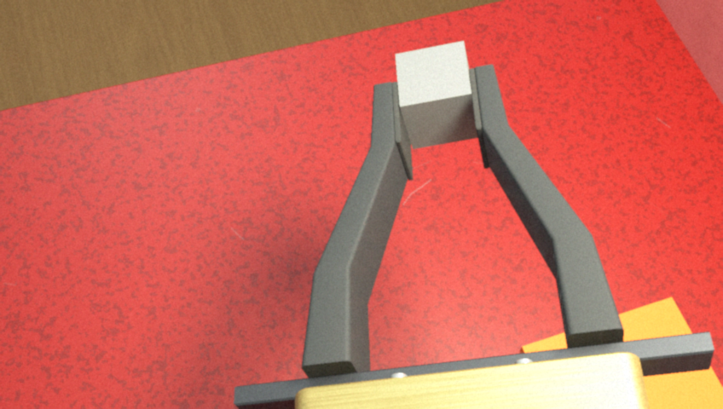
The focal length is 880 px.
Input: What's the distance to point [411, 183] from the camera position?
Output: 46.7 cm
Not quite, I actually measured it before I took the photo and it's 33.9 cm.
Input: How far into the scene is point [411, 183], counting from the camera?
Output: 33.9 cm
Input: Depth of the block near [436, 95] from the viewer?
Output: 21.1 cm
